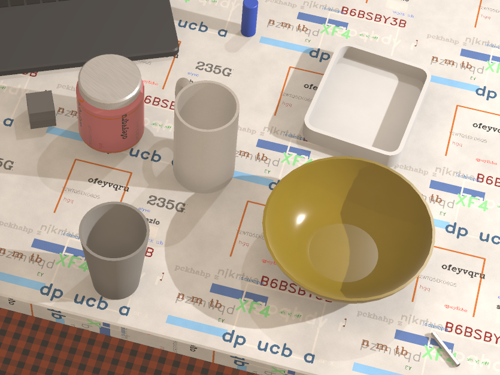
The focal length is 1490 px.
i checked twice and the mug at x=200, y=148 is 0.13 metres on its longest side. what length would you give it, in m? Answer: 0.13 metres
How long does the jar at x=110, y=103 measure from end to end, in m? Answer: roughly 0.11 metres
